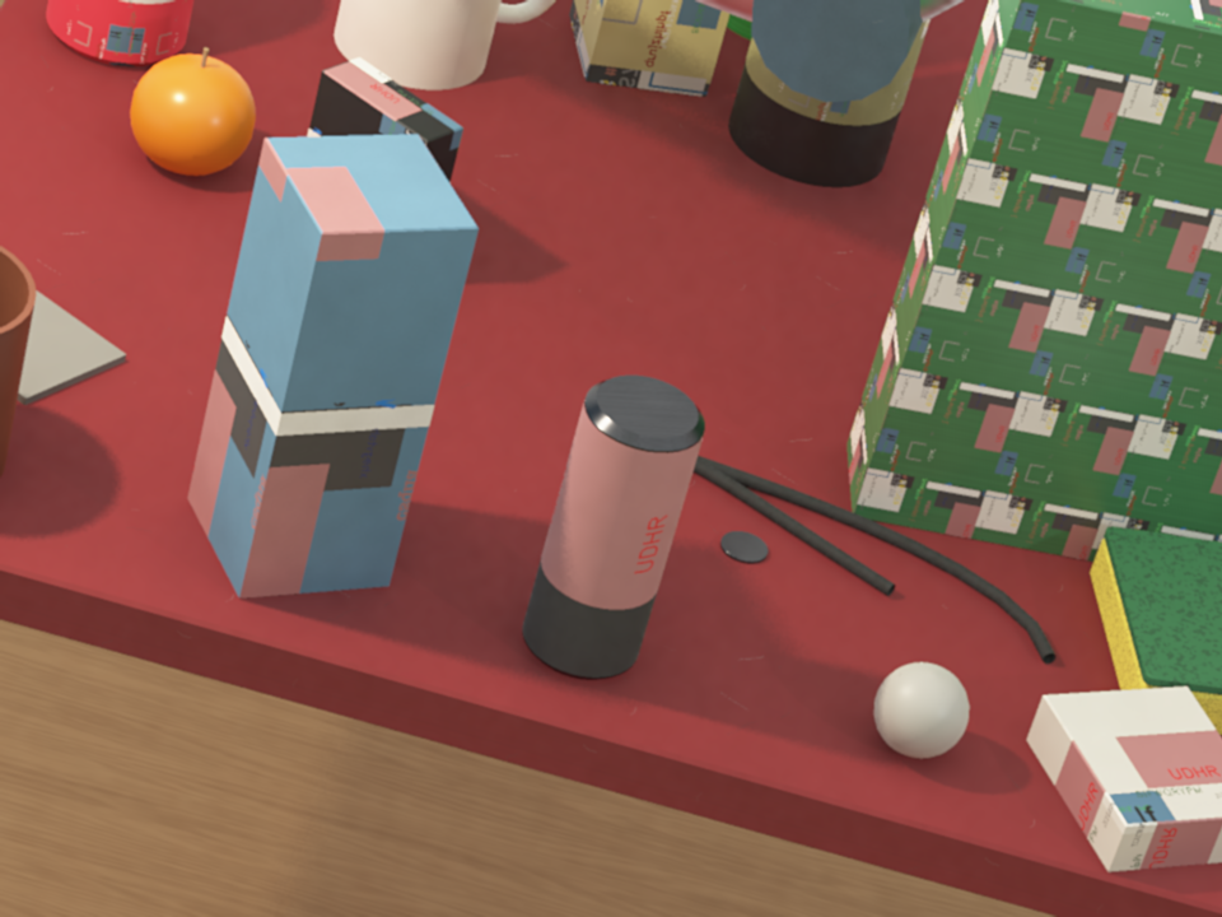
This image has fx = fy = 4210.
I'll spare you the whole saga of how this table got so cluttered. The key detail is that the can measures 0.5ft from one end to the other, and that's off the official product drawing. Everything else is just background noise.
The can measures 0.2ft across.
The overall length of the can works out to 0.5ft.
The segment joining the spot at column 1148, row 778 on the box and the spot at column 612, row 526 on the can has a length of 0.9ft.
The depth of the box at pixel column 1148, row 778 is 6.7ft.
